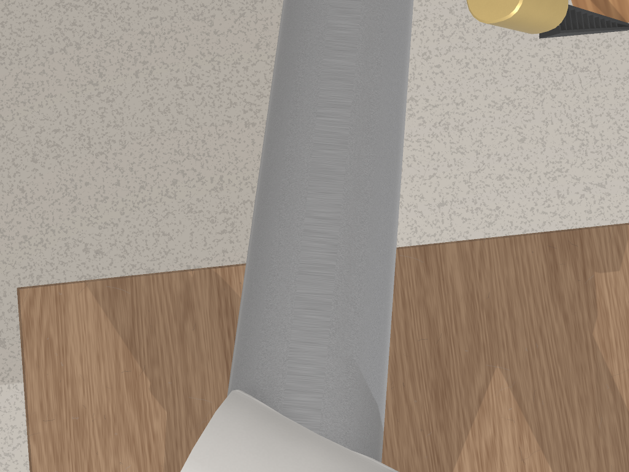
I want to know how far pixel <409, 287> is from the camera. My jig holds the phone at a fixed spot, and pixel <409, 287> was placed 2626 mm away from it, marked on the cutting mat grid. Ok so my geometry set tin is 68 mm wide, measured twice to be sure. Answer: 2626 mm.
